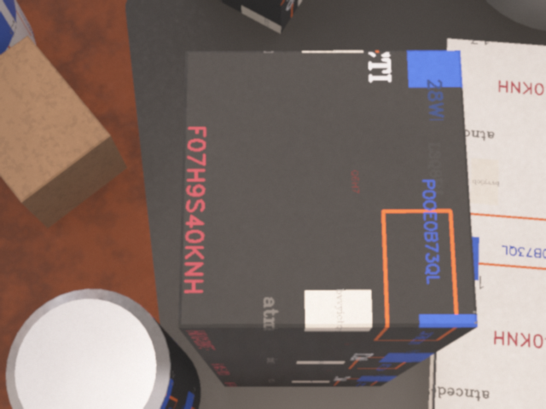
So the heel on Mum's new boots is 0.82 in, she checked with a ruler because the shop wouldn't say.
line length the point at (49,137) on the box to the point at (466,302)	9 in
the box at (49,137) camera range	16 in
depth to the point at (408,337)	9 in
